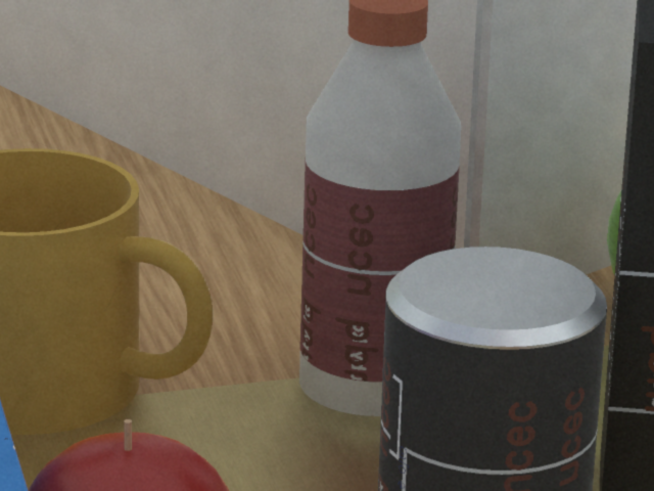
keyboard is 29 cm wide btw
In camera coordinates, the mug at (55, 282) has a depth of 96.5 cm.
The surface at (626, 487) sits 91.5 cm from the camera.
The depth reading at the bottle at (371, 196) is 97.3 cm.
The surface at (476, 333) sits 83.1 cm from the camera.
